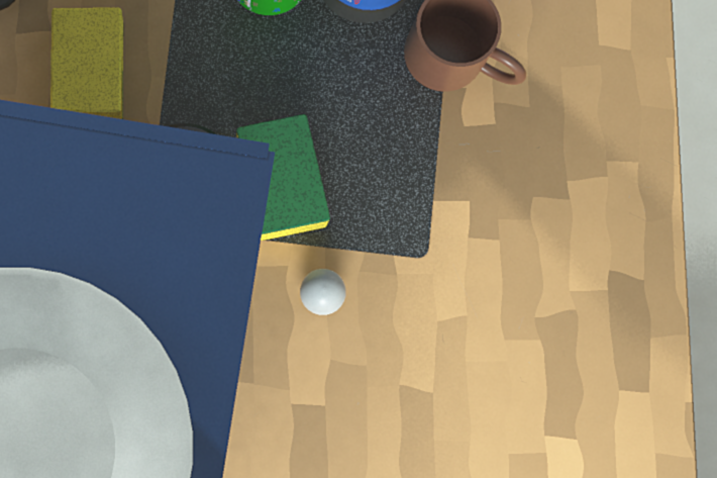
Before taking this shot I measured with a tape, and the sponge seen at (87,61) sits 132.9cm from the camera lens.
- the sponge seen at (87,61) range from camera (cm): 132.9
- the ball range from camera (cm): 129.1
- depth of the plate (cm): 74.1
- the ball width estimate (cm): 3.7
